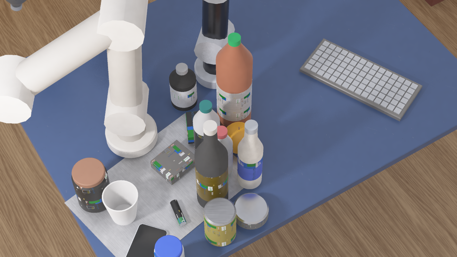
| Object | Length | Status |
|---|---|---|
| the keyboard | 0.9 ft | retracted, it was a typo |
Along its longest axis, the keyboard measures 1 ft.
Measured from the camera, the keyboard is 7.3 ft away.
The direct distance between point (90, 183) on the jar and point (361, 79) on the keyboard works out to 2.6 ft.
